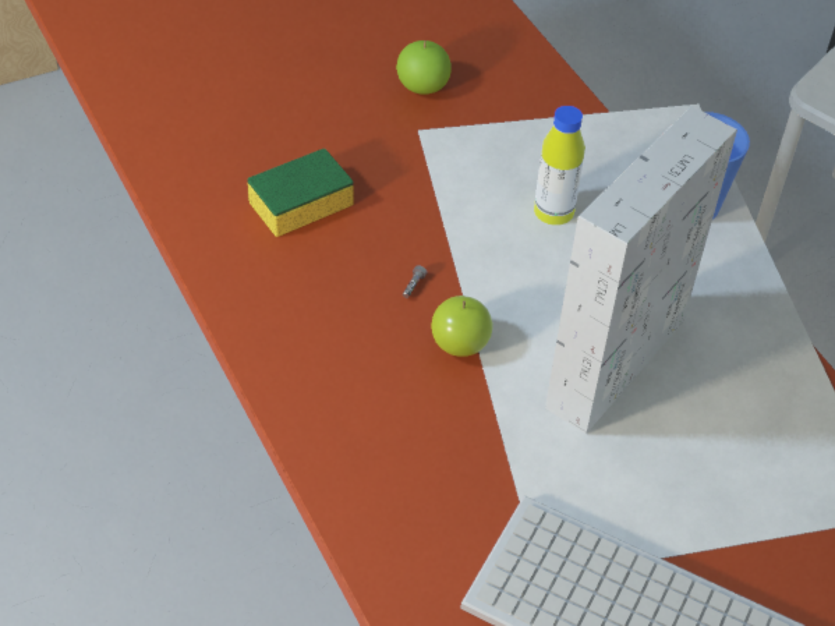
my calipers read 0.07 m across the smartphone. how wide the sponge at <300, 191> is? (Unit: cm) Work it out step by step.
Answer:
Depth ~ 151.0 cm
Opposite edges: (289, 162), (312, 221)
Apparent span = sqrt((312 - 289)**2 + (221 - 162)**2) = 63 px
Focal length ~ 1350 px
Real span = depth * apparent span / focal length = 151.0 * 63 / 1350 = 7.0 cm
